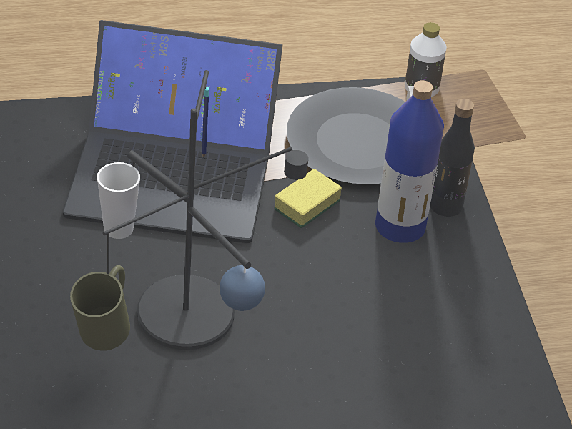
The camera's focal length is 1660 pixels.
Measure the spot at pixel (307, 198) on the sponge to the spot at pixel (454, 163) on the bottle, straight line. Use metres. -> 0.26 m
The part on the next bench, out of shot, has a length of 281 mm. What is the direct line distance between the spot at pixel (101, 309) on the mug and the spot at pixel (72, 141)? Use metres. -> 0.53 m
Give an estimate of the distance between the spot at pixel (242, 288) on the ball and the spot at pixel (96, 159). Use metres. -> 0.63 m
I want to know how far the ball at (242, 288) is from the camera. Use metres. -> 2.4 m
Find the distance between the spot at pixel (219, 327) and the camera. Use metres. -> 2.66 m
